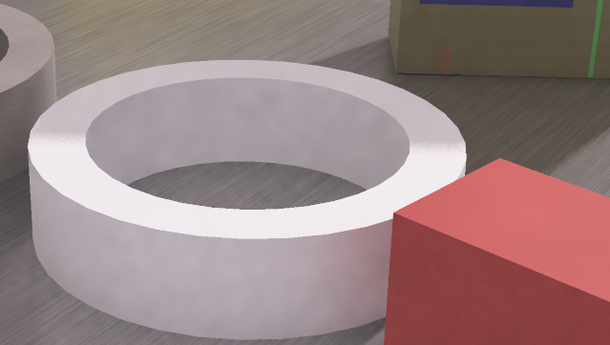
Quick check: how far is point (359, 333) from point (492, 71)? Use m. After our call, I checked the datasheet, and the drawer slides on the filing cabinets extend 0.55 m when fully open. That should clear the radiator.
0.159
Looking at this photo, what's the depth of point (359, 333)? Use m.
0.296
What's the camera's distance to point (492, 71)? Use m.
0.433
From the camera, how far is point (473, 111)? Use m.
0.409
